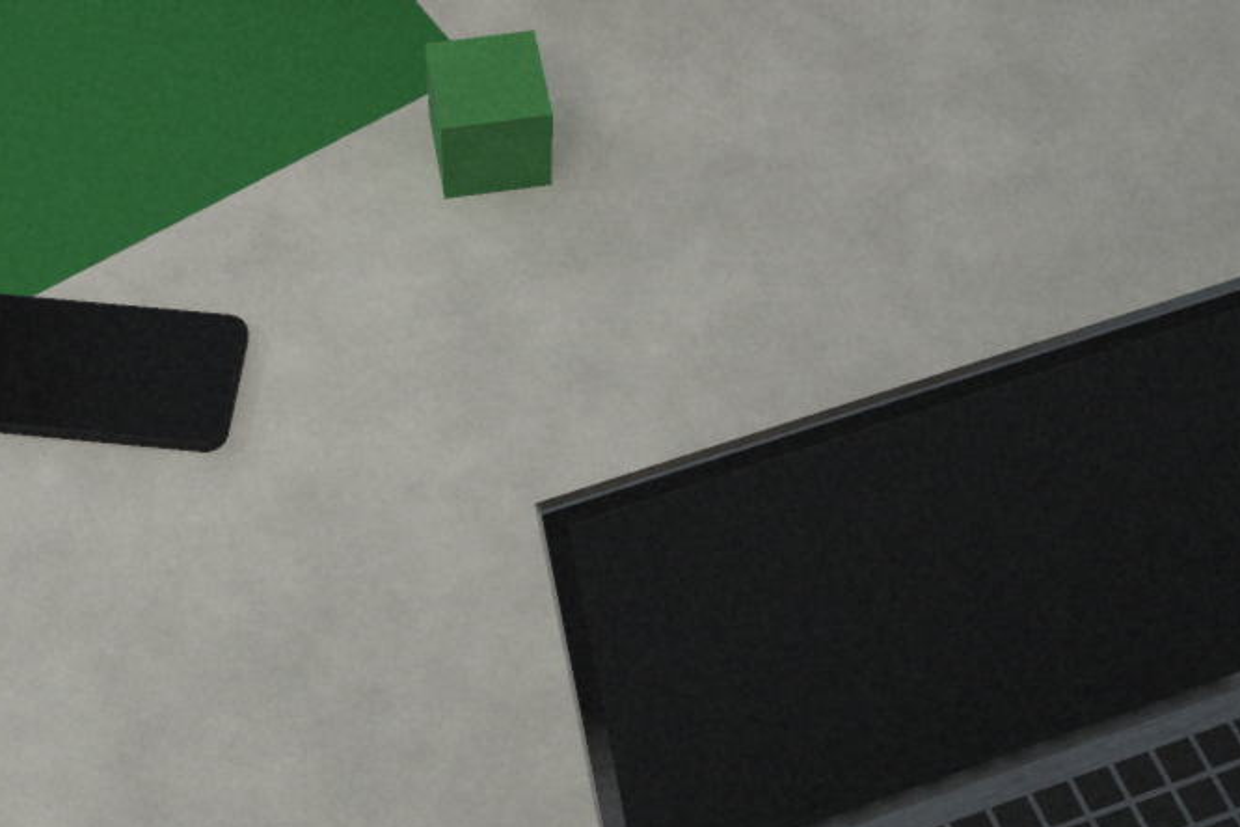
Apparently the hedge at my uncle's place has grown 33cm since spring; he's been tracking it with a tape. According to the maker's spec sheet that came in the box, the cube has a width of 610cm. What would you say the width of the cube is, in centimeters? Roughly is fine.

That 610cm doesn't fit this picture. I'd estimate 6cm.

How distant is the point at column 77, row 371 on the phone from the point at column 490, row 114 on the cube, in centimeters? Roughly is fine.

23cm

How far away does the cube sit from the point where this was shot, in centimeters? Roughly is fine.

105cm

